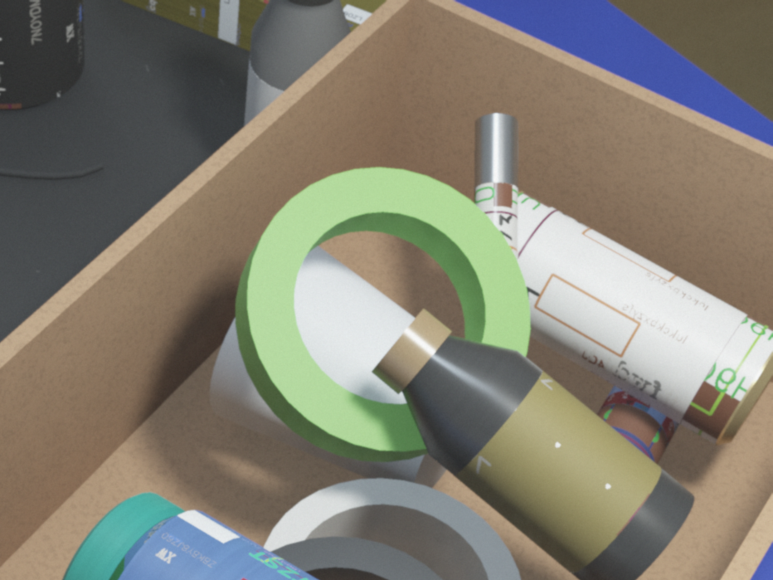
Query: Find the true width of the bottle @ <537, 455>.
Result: ~4.9cm.
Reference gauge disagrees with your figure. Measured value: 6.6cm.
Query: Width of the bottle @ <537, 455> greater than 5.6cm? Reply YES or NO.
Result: YES.
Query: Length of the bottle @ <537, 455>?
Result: ~15.7cm.
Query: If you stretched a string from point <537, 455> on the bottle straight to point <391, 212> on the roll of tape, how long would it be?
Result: ~16.3cm.
